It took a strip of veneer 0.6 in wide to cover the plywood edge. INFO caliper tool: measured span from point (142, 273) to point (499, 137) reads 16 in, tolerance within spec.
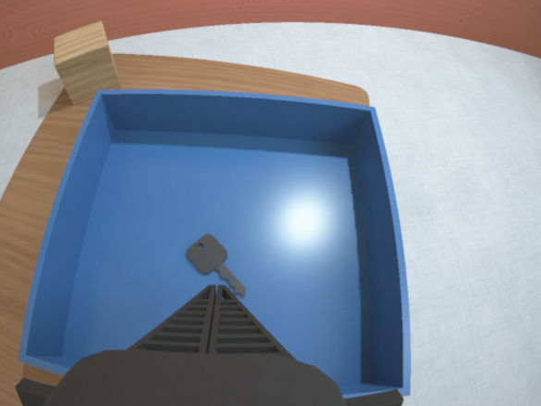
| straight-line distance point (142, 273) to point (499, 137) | 16 in |
